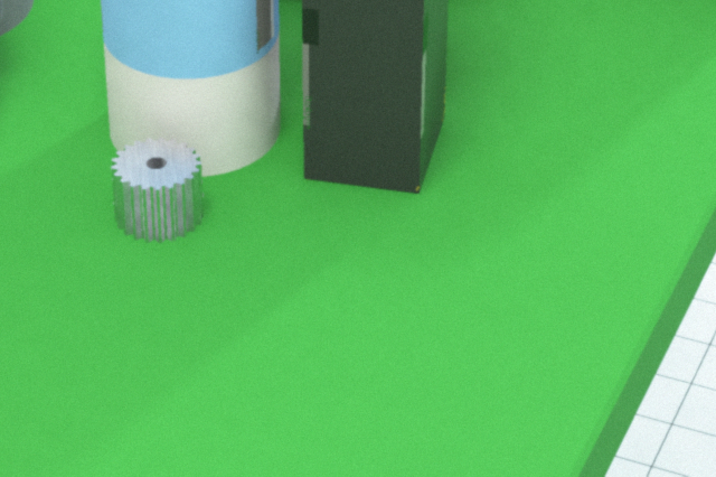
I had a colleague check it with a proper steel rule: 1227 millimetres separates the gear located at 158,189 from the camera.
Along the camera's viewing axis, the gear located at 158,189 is 1227 millimetres out.
